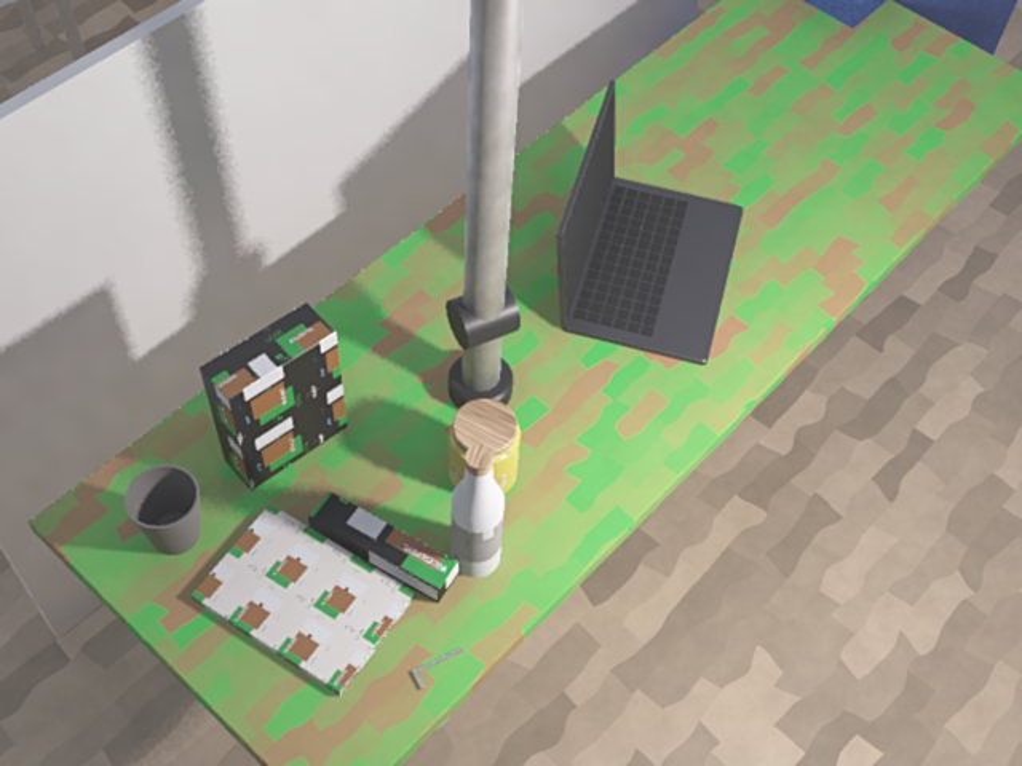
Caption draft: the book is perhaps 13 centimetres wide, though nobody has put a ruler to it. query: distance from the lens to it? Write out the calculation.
Actual size ~ 14.7 cm
Opposite edges: (269, 648), (336, 545)
Size in the image = sqrt((336 - 269)**2 + (648 - 545)**2) = 123 px
Focal length ~ 1270 px
Distance from the camera = focal length * actual size / size in the image = 1270 * 14.7 / 123 = 151.8 cm
